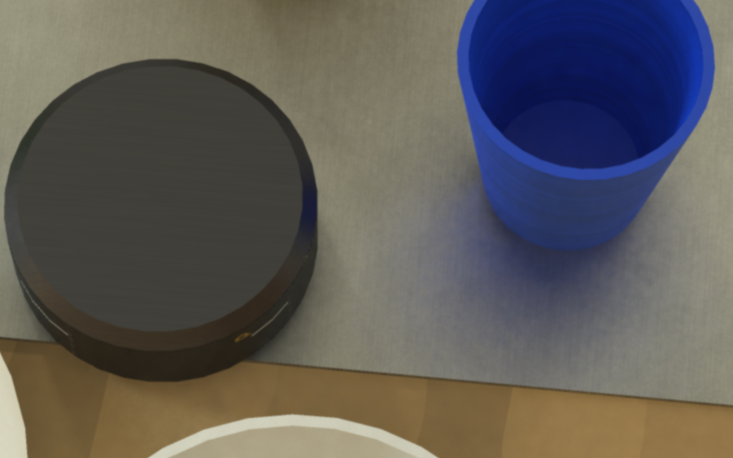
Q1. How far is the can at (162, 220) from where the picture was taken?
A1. It's 0.88 m away.

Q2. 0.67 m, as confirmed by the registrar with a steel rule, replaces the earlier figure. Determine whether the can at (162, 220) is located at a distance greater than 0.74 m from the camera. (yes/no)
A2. No

